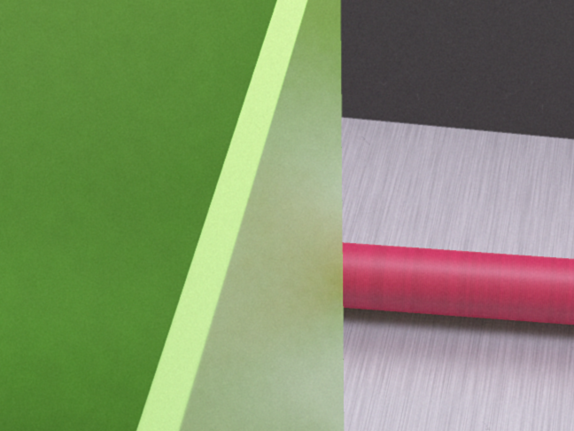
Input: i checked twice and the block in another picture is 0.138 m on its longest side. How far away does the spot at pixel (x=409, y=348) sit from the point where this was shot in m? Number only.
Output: 0.641
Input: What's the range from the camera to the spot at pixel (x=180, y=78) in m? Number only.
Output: 0.498
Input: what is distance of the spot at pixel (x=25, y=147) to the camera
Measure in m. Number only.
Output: 0.523
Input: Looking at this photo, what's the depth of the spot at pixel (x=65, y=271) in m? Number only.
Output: 0.552
